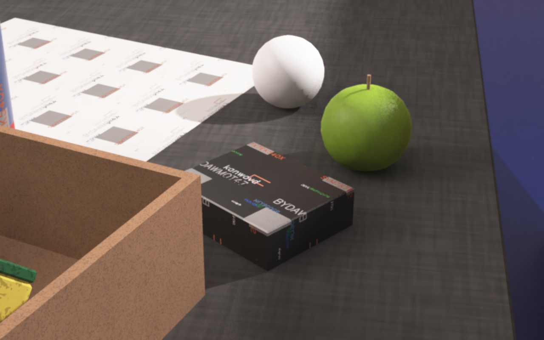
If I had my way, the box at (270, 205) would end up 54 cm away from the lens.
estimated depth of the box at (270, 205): 54.1 cm
